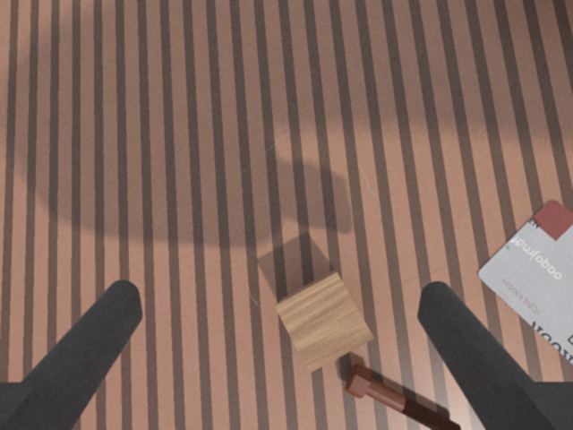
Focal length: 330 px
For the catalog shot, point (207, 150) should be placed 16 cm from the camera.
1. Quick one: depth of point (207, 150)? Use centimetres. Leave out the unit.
19
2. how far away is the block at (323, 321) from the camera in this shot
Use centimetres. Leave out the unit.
14
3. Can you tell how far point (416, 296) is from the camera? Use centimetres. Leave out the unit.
17
